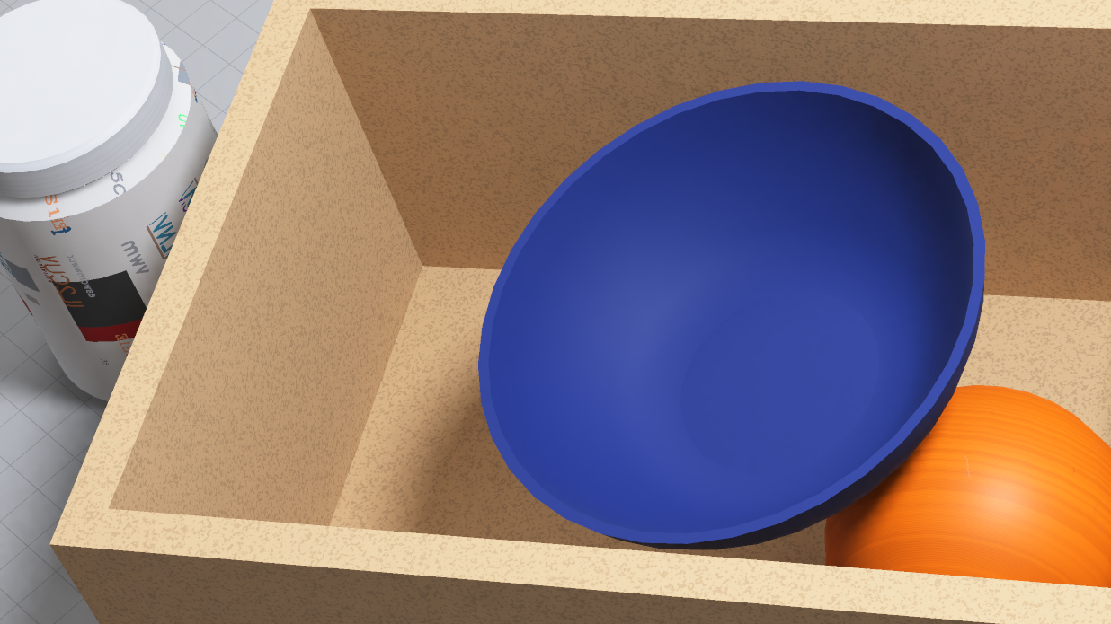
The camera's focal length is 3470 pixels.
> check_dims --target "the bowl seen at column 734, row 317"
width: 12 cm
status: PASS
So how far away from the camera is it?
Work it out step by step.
Physical size = 12.0 cm, as given
Edge pixels: (509, 470), (962, 168)
Size in pixels = √((962 − 509)² + (470 − 168)²) = 544 px
Distance from the camera = focal length × physical size / size in pixels = 3470 × 12.0 / 544 = 76.5 cm
